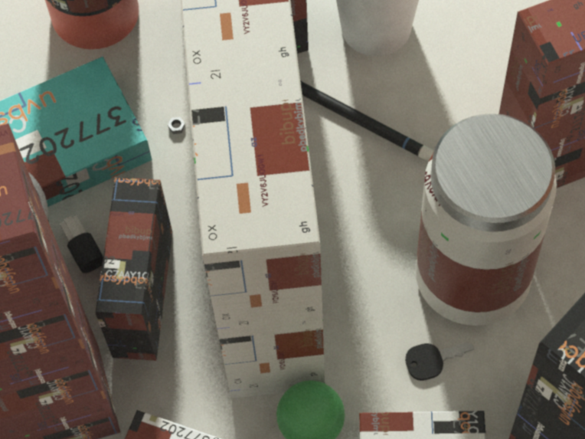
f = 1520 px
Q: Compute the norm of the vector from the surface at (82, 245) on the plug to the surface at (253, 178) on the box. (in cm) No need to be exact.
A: 23
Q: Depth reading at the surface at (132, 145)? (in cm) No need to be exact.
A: 96
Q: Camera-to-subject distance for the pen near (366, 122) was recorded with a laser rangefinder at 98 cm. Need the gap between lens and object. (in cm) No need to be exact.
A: 98
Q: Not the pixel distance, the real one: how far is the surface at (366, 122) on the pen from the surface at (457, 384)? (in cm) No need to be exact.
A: 18
